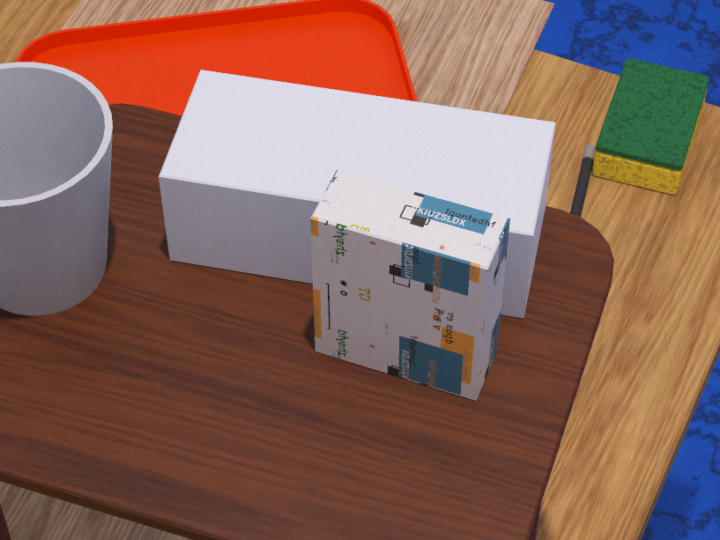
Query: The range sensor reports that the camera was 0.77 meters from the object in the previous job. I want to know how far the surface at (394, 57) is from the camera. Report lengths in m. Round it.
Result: 1.23
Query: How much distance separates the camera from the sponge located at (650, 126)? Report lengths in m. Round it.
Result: 1.15
